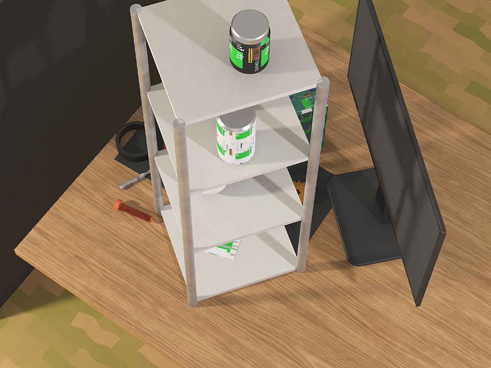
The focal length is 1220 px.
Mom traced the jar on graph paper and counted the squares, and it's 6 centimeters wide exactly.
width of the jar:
6 centimeters
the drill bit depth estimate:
262 centimeters
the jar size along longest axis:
10 centimeters
